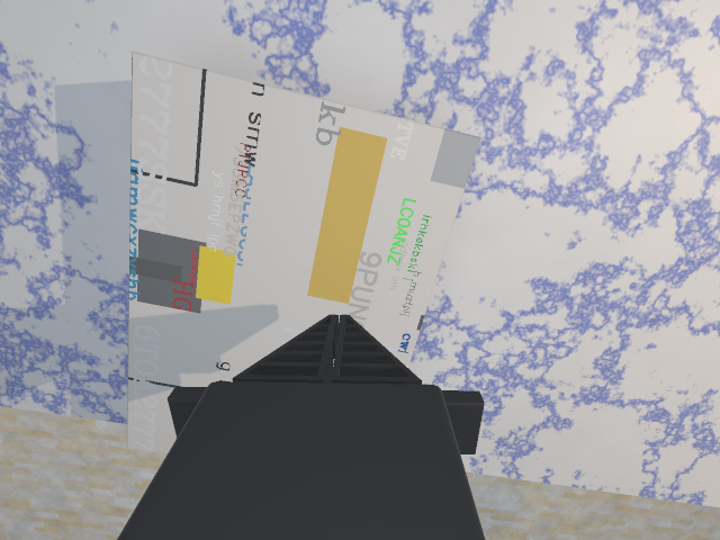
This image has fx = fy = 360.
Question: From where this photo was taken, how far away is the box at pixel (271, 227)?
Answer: 18.1cm.

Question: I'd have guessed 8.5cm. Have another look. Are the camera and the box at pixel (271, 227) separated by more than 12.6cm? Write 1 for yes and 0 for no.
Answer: 1

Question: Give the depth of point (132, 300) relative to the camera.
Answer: 19.4cm.

